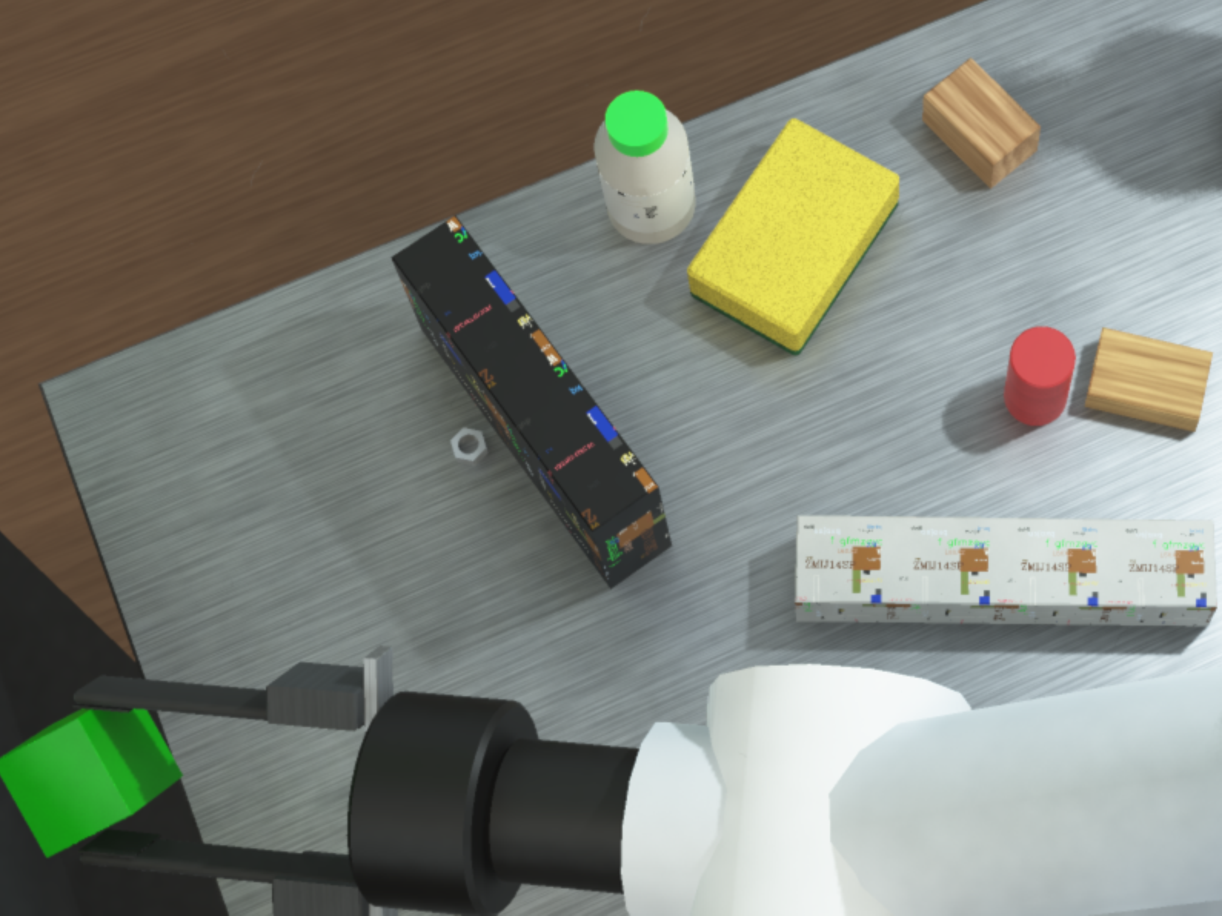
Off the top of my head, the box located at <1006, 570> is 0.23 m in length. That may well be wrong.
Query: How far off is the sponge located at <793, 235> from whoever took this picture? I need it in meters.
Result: About 1.34 m.
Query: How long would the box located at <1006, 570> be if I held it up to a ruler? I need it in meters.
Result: It comes to about 0.2 m.
